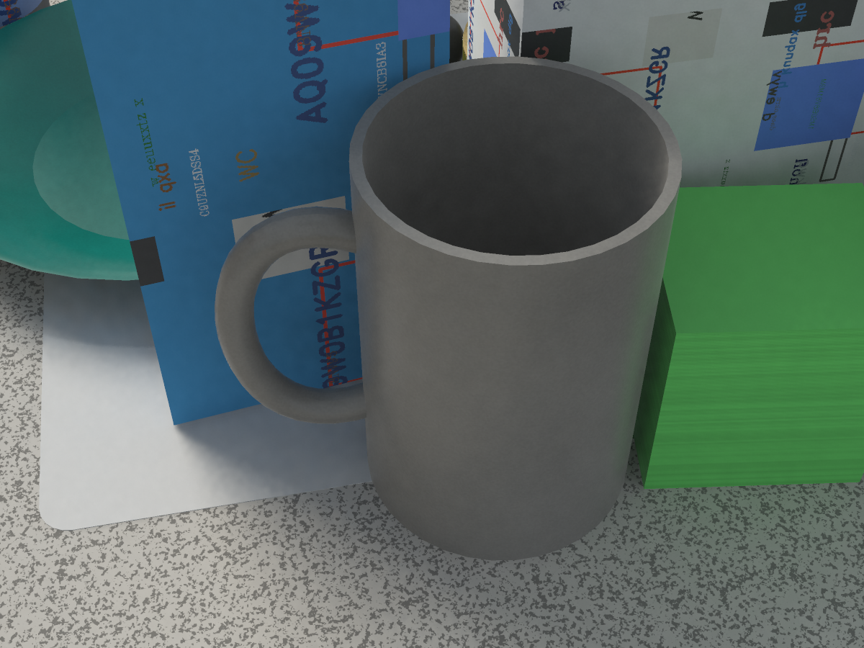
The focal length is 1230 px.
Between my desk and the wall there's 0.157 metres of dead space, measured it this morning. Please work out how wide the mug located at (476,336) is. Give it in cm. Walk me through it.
Distance from the camera ≈ 29.9 cm
Endpoints: (227, 255), (651, 335)
Span in the image = sqrt((651 - 227)^2 + (335 - 255)^2) = 431 px
Real span = distance from the camera * span in the image / focal length = 29.9 * 431 / 1230 = 10.5 cm
